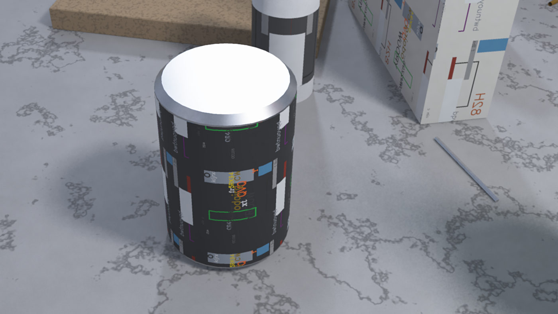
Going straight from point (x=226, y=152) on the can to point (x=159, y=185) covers 12.6 centimetres.
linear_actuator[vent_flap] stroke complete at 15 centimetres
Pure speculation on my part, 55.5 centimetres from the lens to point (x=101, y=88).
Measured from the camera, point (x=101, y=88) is 54.4 centimetres away.
